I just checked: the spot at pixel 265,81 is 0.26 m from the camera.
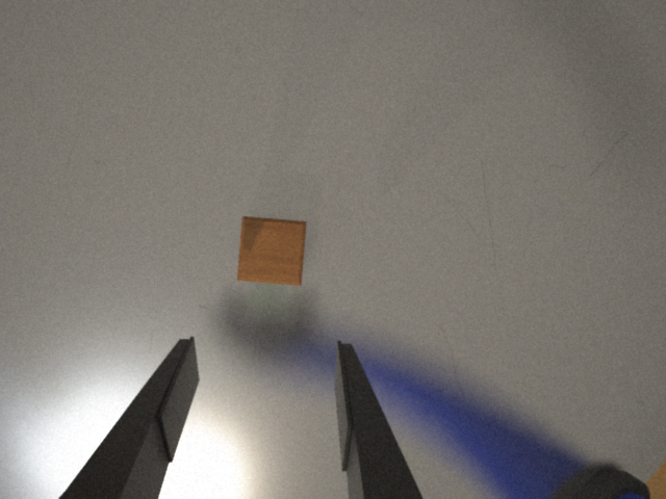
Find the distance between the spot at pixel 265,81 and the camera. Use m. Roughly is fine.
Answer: 0.26 m.
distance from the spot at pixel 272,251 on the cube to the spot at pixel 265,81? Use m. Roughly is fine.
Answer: 0.11 m.
